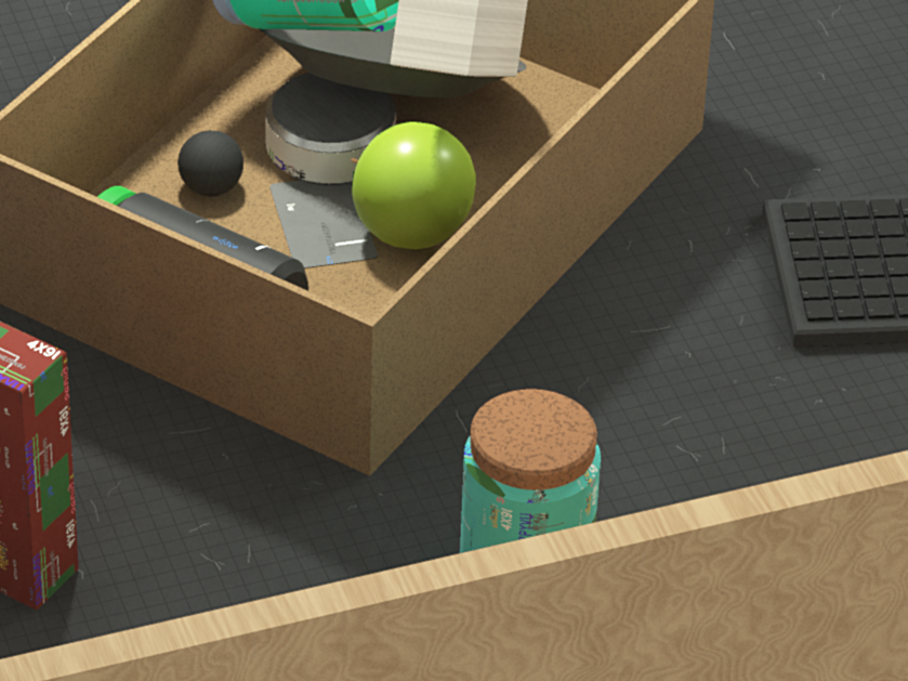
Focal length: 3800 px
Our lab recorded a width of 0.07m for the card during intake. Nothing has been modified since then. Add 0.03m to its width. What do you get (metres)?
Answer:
0.1m
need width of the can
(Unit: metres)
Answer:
0.1m
